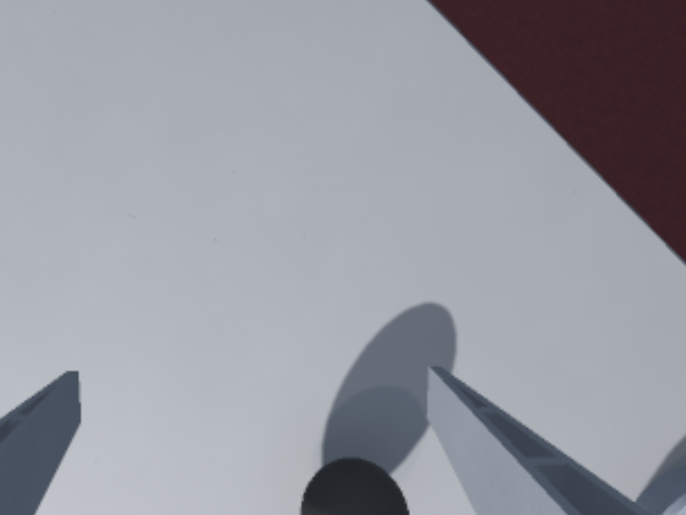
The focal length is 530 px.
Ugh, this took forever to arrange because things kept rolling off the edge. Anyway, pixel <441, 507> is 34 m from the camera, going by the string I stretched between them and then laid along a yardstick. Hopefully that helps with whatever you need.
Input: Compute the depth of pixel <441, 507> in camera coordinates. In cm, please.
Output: That 34 m doesn't fit this picture. I'd estimate 33.9 centimeters.
